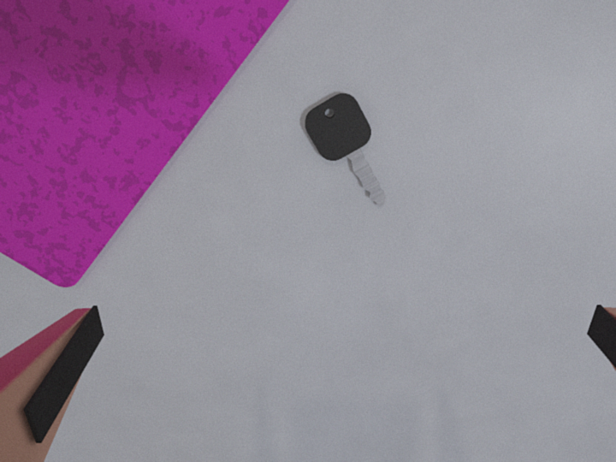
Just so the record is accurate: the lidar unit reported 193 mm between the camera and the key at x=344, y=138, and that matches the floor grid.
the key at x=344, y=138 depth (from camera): 193 mm.
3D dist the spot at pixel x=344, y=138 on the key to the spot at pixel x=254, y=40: 51 mm.
